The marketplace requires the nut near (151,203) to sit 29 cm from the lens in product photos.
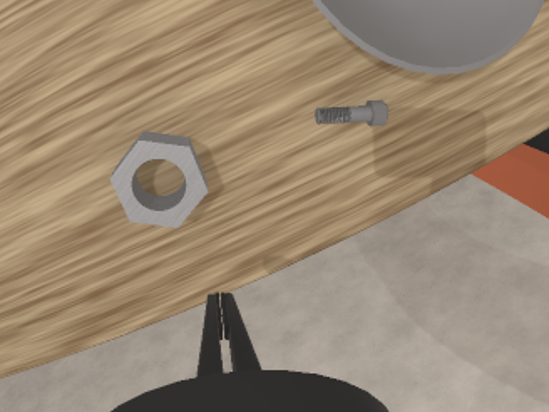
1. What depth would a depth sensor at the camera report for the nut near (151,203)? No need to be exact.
About 21 cm
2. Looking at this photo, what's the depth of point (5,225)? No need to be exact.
About 22 cm
